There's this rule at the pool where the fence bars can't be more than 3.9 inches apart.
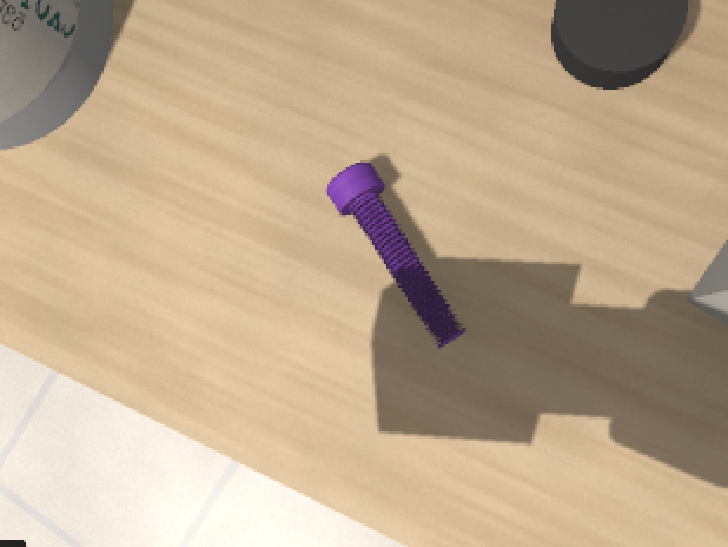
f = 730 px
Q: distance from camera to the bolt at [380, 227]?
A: 6.5 inches.
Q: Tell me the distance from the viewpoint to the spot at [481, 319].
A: 6.7 inches.
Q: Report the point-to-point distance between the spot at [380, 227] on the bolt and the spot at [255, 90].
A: 2 inches.
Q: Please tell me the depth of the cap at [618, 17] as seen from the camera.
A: 6.2 inches.
